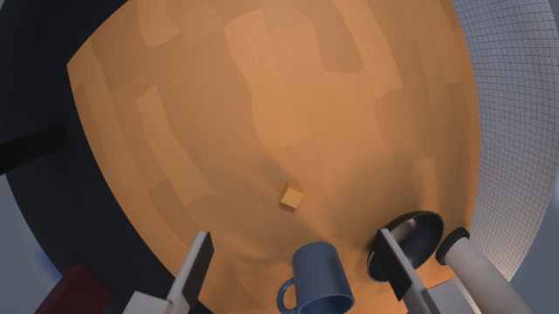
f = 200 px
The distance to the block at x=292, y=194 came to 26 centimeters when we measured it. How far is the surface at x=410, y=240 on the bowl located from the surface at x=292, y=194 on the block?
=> ~28.7 centimeters
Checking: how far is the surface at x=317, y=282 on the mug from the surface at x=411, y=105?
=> ~29.2 centimeters
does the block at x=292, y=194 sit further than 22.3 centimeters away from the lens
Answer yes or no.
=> yes
